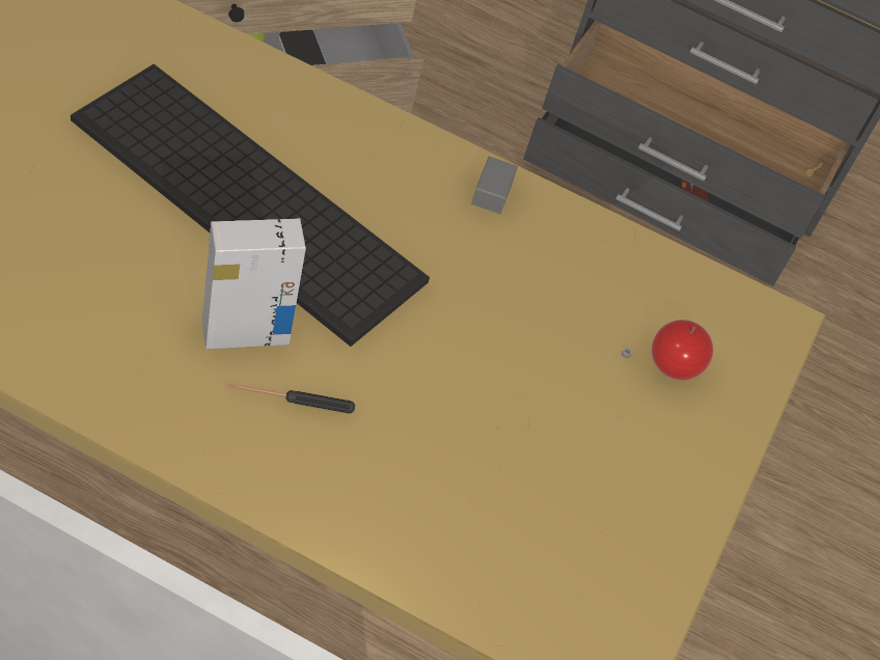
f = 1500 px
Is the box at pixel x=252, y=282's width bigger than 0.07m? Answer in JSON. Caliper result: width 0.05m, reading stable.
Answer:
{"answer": false}
